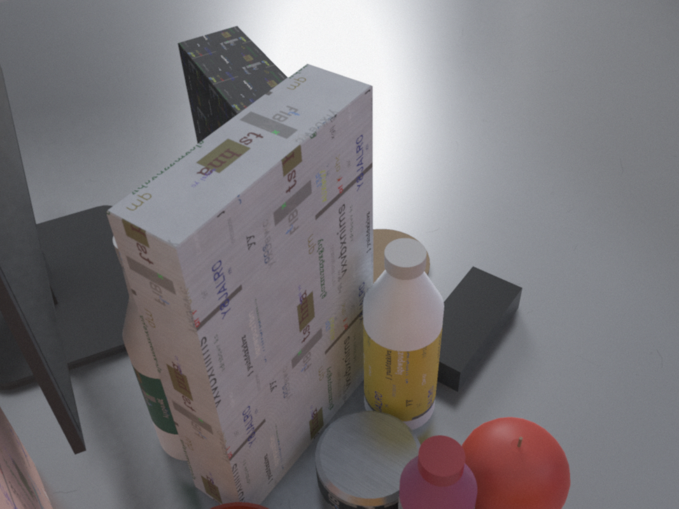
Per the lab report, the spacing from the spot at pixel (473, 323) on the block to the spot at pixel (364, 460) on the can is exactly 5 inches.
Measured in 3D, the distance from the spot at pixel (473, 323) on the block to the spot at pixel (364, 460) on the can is 5 inches.
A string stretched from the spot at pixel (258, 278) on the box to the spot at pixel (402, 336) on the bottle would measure 4.1 inches.
